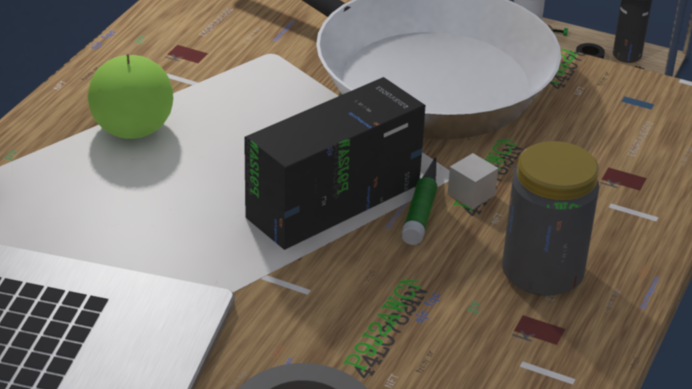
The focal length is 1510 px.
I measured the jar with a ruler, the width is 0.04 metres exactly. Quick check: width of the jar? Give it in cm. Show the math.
Actual size ≈ 4.0 cm (as stated)
Answer: 4.0 cm
